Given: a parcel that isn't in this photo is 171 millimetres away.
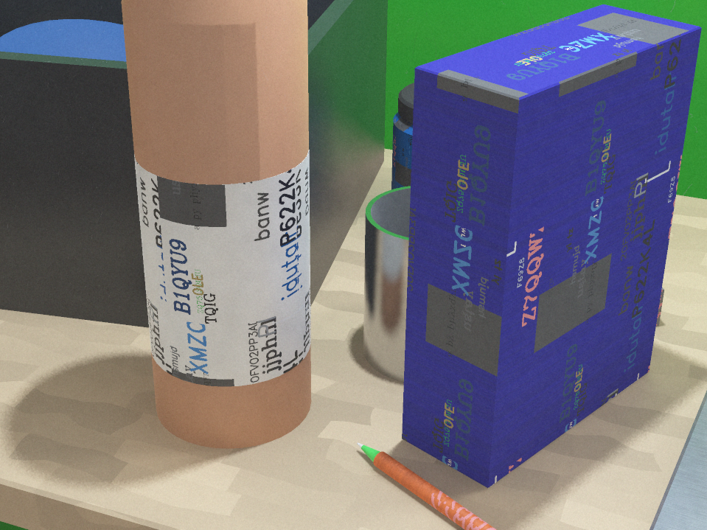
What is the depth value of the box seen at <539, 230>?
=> 545 millimetres
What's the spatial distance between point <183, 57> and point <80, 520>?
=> 240 millimetres
